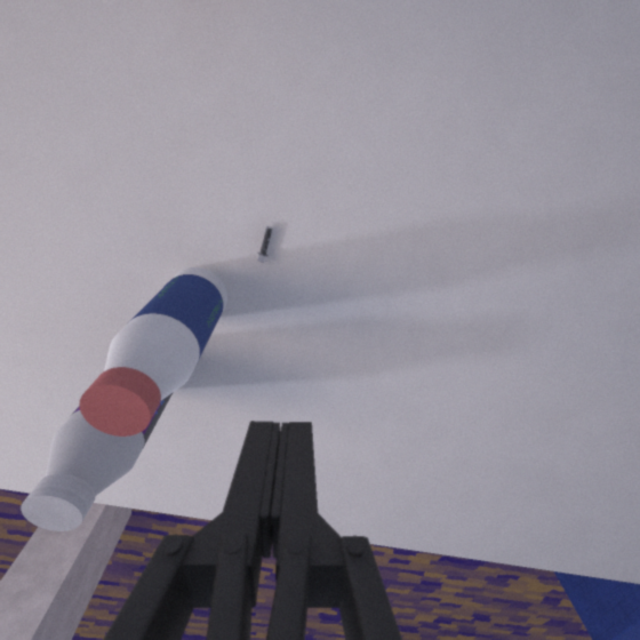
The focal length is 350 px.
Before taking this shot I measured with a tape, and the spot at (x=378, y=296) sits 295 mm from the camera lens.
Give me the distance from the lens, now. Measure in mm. 295 mm, as you mentioned.
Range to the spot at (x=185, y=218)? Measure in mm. The camera is 261 mm from the spot at (x=185, y=218).
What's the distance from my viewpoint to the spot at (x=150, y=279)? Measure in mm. That's 282 mm.
